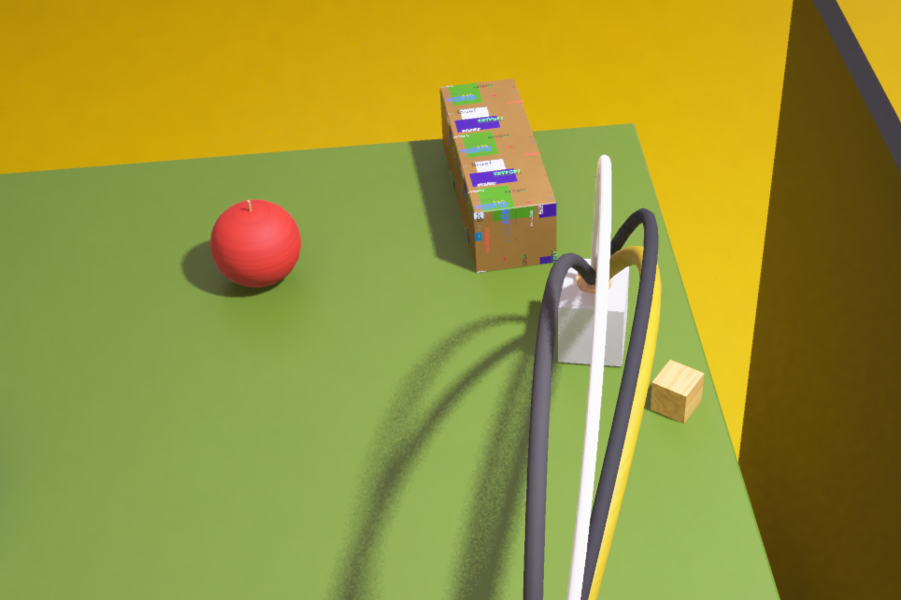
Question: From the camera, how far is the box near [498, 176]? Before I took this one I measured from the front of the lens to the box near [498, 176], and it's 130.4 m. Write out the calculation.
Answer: 130.4 m can't be right, so I'll go by the picture.
Physical size ≈ 7.8 cm
Edge pixels: (454, 185), (542, 162)
Apparent size = √((542 − 454)² + (185 − 162)²) = 91 px
Focal length ≈ 1530 px
Distance from the camera = focal length × physical size ÷ apparent size = 1530 × 7.8 ÷ 91 = 131.1 cm
